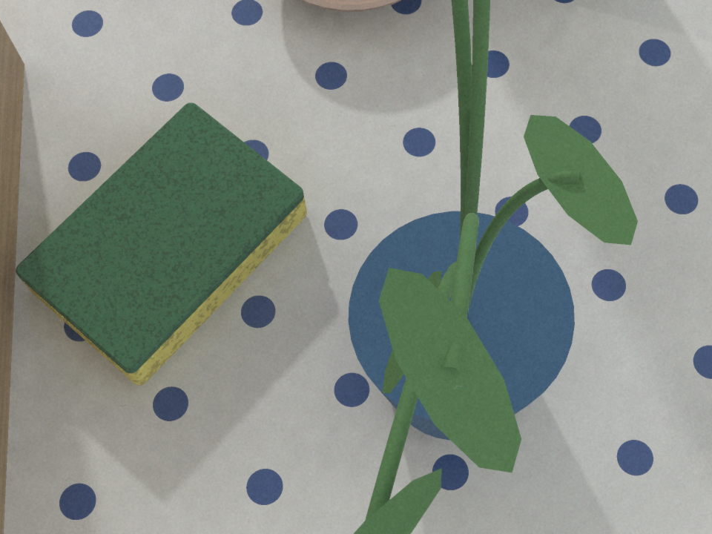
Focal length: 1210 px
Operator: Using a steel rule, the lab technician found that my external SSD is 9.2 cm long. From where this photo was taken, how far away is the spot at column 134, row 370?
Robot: 50.7 cm or so.
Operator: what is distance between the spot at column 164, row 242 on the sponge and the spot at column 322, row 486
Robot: Estimated: 12.5 cm.
